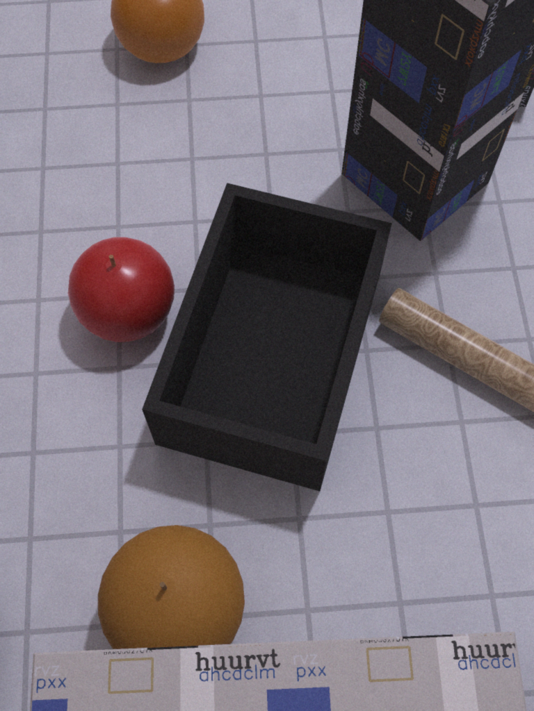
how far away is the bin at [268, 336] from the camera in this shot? 55.8 centimetres
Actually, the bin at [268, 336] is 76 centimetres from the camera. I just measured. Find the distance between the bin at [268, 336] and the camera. 76 centimetres
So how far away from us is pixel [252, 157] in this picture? 84.2 centimetres
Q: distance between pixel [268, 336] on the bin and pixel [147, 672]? 40.1 centimetres
